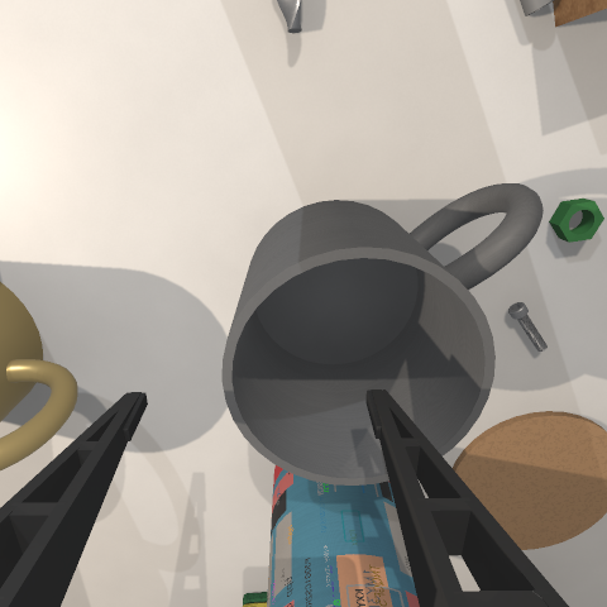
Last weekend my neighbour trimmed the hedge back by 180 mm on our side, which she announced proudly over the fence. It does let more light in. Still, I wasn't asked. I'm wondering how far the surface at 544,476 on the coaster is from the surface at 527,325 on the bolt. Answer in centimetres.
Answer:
9.4 centimetres.
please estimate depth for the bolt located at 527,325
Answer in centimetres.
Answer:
21.4 centimetres.
